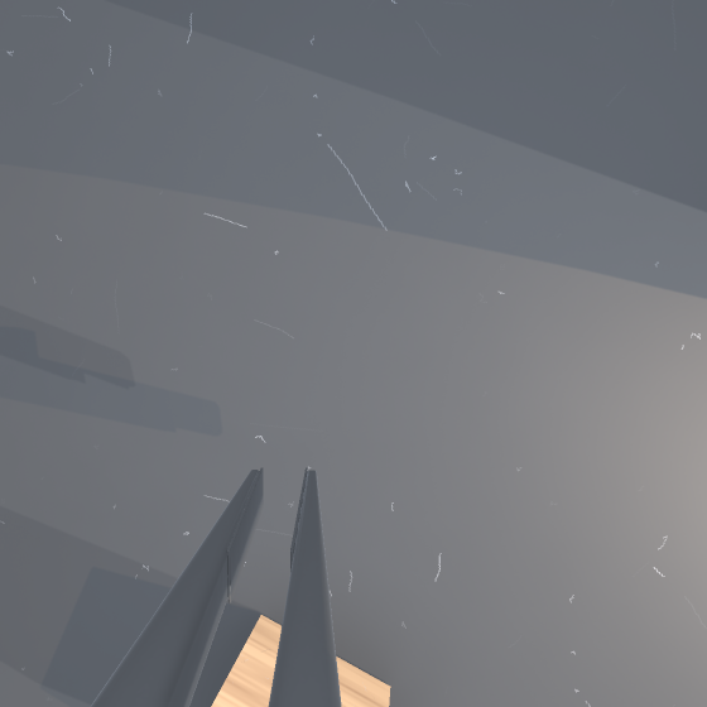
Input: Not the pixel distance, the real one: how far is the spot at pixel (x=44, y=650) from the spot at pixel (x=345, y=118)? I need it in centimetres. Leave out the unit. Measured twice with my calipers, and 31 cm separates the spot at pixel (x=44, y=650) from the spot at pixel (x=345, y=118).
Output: 31
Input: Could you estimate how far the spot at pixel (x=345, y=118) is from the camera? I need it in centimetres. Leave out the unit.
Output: 21.3
